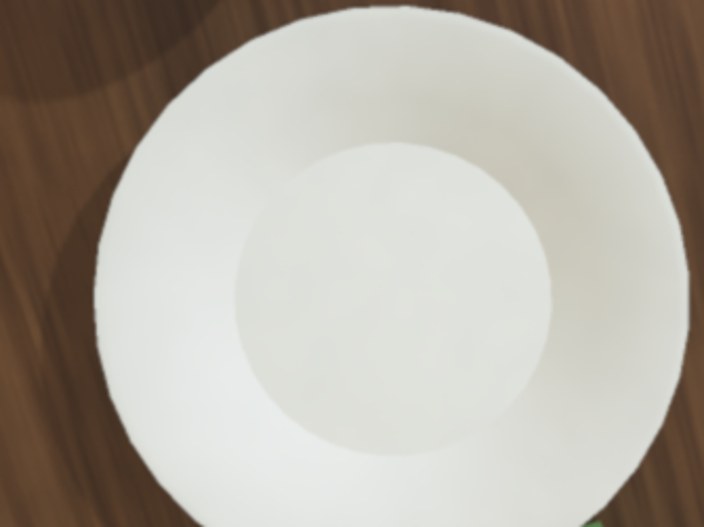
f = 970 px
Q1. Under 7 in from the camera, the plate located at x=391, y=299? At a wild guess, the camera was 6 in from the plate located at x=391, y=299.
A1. No.

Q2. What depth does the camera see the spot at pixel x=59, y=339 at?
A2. ~12 in.

